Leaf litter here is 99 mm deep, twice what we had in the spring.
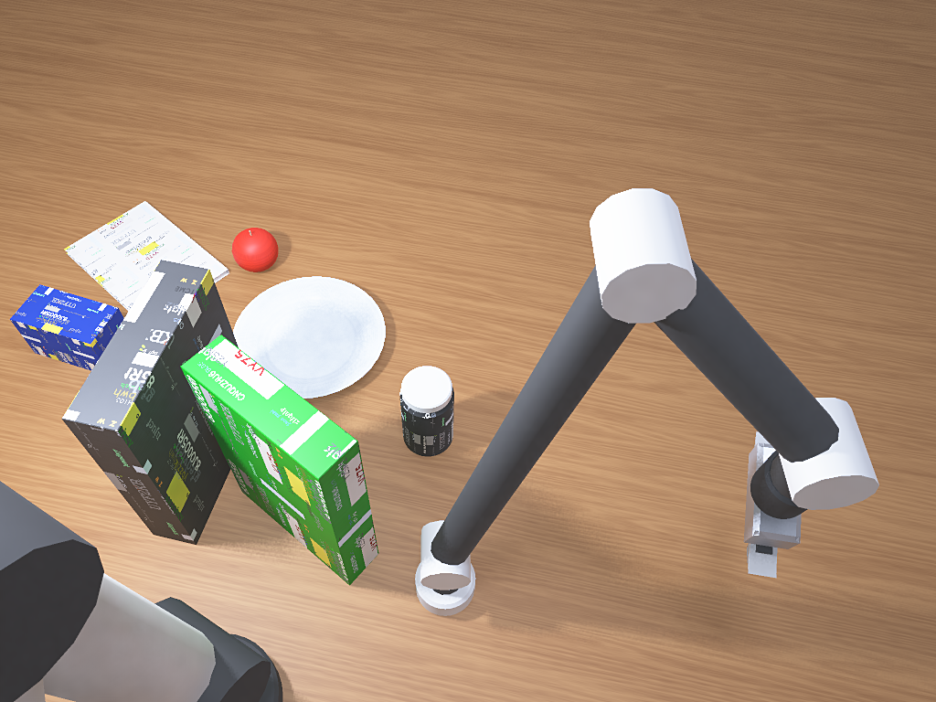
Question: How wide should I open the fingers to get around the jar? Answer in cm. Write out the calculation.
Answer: Depth ≈ 96.5 cm
Endpoints: (401, 411), (453, 411)
Apparent span = 453 - 401 = 52 px
Focal length ≈ 770 px
True span = depth · apparent span / focal length = 96.5 · 52 / 770 = 6.5 cm
